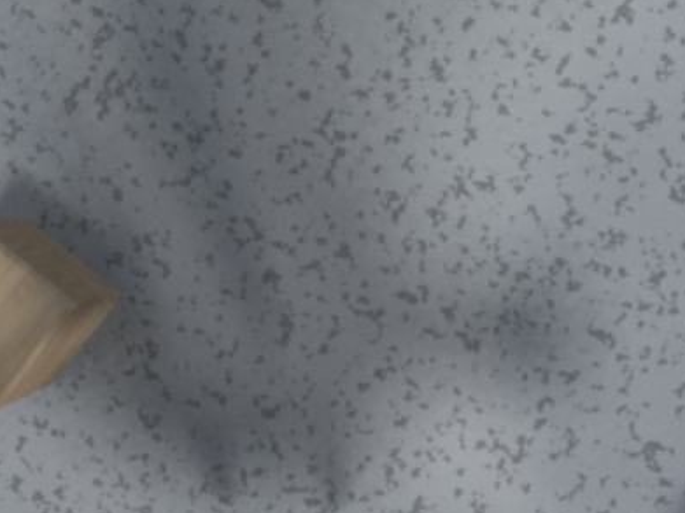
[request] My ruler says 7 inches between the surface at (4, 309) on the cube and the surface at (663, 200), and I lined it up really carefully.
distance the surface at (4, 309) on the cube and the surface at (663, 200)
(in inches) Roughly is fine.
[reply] 7
